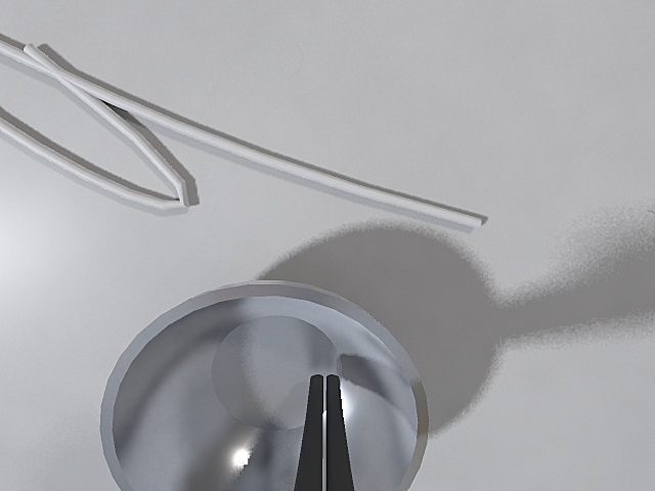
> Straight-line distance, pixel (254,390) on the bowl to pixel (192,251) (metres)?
0.051 metres
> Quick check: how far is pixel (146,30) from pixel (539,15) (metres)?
0.109 metres
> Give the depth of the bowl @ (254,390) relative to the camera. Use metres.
0.122 metres
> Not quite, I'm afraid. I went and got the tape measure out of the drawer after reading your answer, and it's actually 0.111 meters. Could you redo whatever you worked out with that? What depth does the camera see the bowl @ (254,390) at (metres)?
0.111 metres
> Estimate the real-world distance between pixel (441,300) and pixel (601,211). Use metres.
0.053 metres
